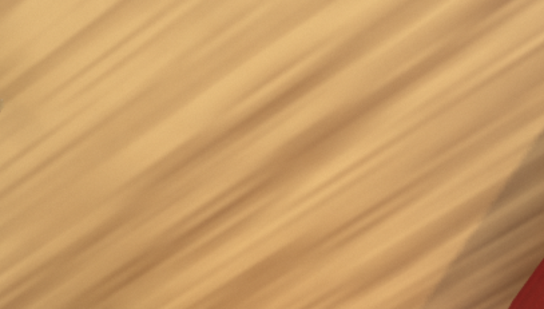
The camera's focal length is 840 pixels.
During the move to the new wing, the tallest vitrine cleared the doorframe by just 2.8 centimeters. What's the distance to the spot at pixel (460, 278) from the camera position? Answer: Roughly 16.3 centimeters.
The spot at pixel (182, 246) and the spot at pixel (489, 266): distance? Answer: Roughly 5.9 centimeters.
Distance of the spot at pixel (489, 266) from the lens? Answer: Roughly 16.3 centimeters.
